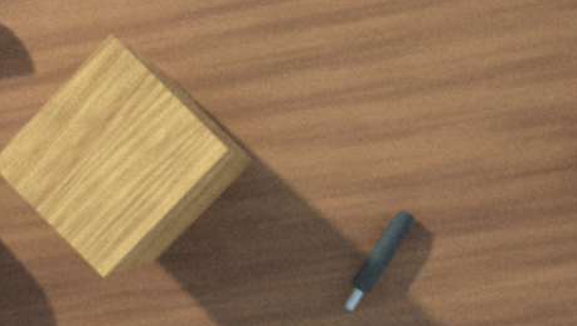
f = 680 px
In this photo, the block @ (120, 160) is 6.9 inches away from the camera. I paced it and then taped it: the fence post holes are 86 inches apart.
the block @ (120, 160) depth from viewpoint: 6.9 inches
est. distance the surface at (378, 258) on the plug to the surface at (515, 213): 1.9 inches
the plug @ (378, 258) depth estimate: 8.4 inches
